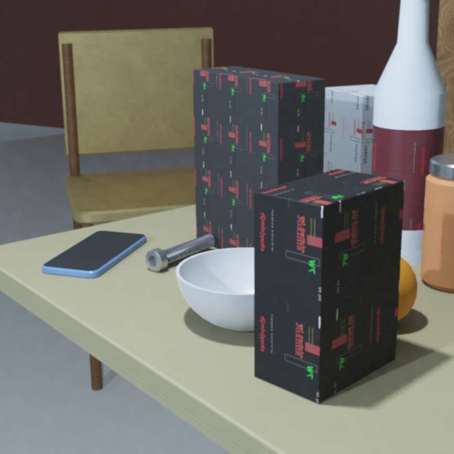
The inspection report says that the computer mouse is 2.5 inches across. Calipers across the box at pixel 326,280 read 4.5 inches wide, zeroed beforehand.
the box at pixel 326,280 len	6.6 inches
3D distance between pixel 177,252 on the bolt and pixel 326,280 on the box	12.9 inches
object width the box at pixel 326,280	4.5 inches
